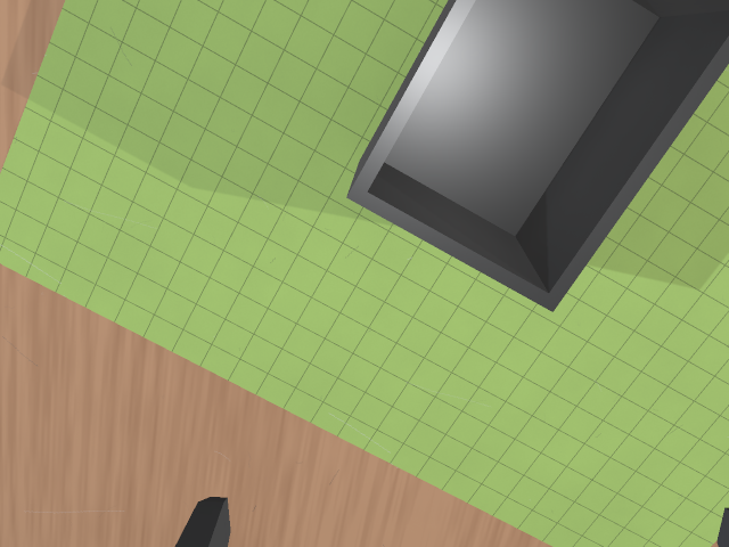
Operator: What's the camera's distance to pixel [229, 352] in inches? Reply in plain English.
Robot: Pixel [229, 352] has a depth from the camera of 14 inches.
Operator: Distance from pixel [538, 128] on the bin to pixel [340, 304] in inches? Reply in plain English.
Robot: The direct distance between pixel [538, 128] on the bin and pixel [340, 304] works out to 5 inches.
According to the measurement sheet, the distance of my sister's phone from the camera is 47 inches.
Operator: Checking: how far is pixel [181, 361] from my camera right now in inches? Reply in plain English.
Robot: Pixel [181, 361] sits 15 inches from the camera.
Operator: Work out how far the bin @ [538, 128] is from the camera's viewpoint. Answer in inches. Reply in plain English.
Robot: The camera is separated from the bin @ [538, 128] by 13 inches.
